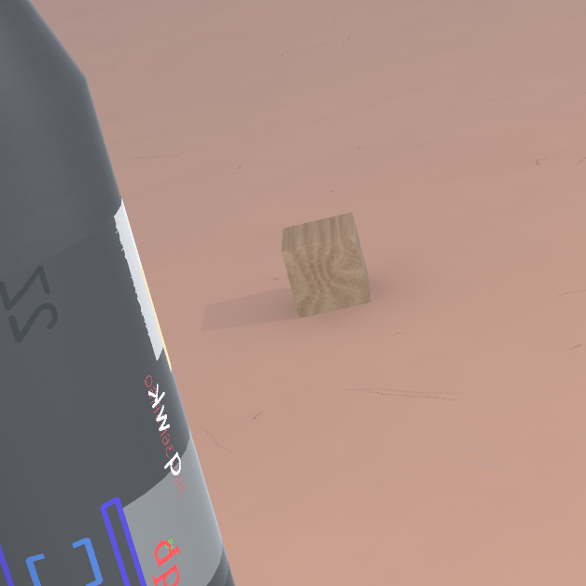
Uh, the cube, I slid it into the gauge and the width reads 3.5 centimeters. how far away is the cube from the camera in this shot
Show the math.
True span ≈ 3.5 cm (as stated)
Edges: (287, 274), (363, 256)
Apparent span = √((363 - 287)² + (274 - 256)²) = 78 px
Focal length ≈ 1510 px
Depth = focal length × true span / apparent span = 1510 × 3.5 / 78 = 67.8 cm
